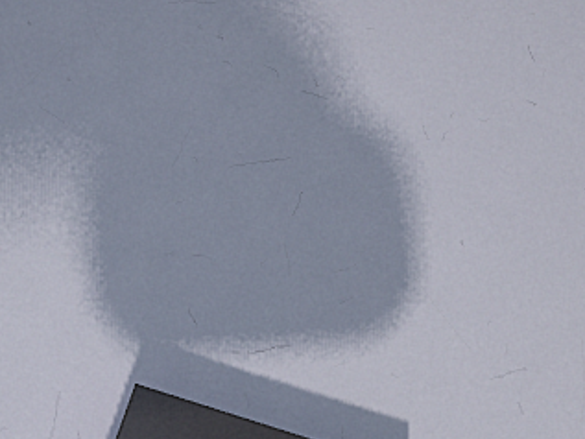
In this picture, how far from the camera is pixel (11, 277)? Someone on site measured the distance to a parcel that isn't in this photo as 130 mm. about 208 mm
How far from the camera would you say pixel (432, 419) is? about 211 mm
